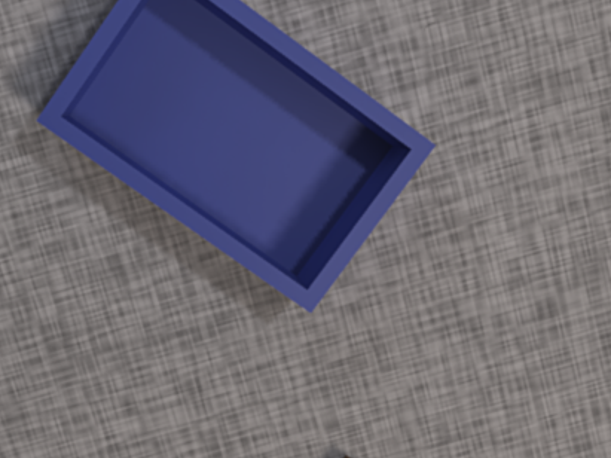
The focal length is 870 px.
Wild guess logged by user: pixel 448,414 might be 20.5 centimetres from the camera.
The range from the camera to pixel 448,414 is 40.3 centimetres.
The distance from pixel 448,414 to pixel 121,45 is 21.9 centimetres.
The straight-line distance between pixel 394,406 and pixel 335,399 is 2.7 centimetres.
